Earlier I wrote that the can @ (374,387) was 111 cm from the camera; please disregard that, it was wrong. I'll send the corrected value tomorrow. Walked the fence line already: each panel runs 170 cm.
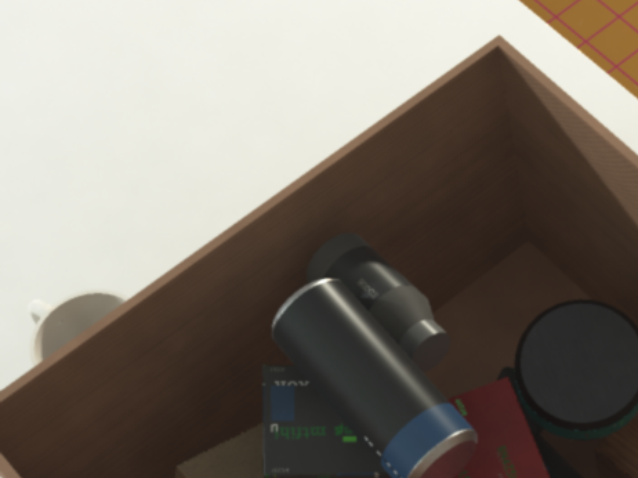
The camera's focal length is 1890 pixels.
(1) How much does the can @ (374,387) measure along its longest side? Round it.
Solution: About 14 cm
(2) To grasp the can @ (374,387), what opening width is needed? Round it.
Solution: About 5 cm
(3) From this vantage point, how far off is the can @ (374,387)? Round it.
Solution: About 107 cm
